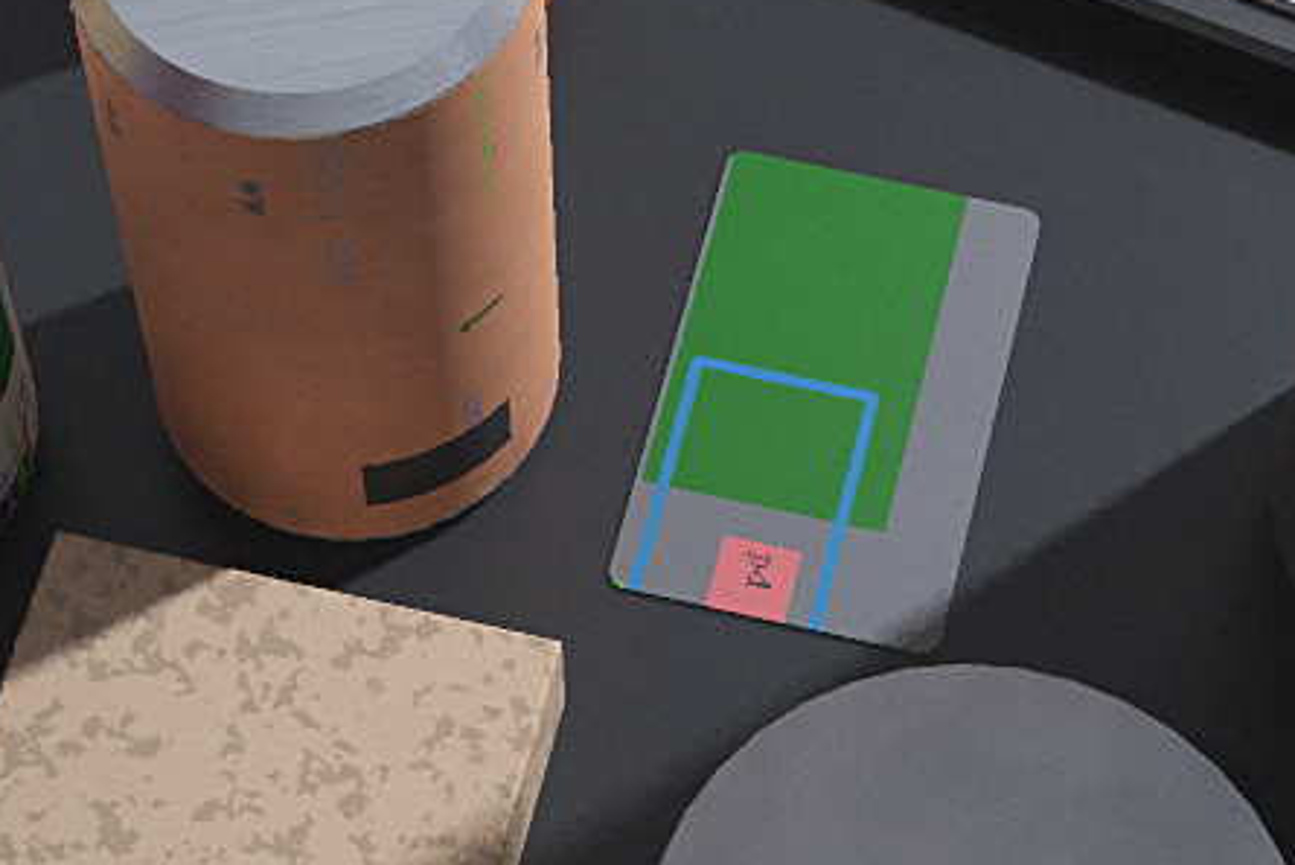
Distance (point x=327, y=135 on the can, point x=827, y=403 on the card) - 0.14 m.
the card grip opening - 0.053 m.
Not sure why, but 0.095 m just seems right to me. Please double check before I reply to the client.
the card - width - 0.053 m.
